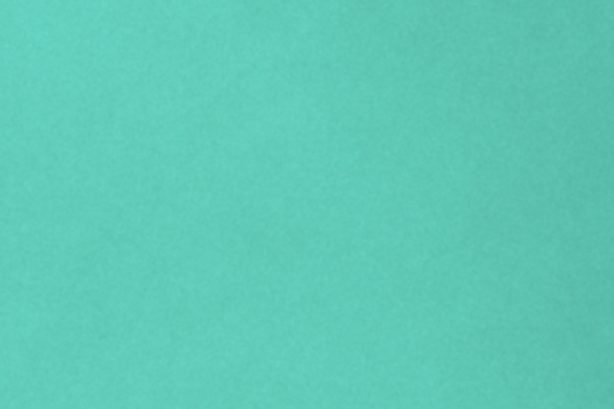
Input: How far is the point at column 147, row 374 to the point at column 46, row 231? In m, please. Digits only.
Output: 0.021
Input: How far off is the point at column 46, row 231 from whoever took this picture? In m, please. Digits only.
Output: 0.422
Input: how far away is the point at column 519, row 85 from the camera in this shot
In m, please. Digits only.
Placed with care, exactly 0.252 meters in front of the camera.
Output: 0.252
